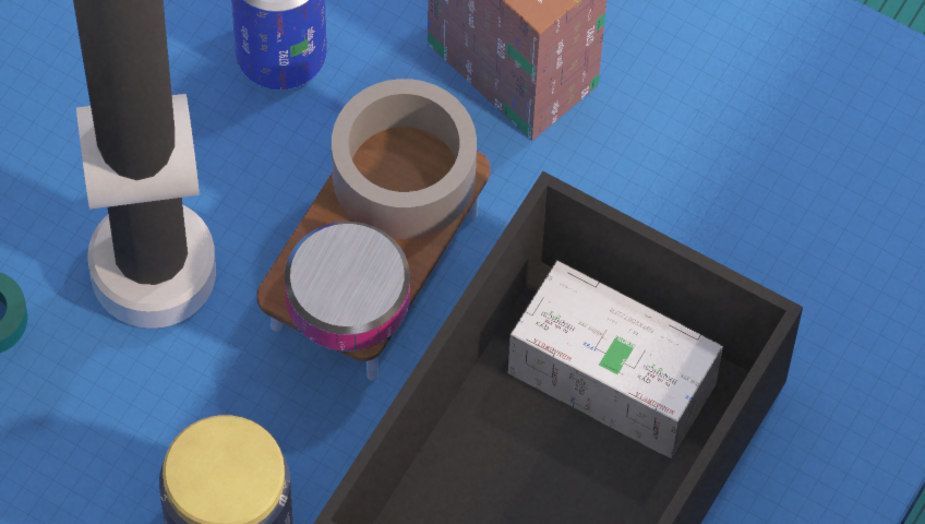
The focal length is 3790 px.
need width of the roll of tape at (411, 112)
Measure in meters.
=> 0.1 m
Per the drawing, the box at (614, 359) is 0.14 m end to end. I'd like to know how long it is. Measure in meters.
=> 0.14 m
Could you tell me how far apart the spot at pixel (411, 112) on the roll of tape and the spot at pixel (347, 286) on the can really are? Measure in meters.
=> 0.15 m
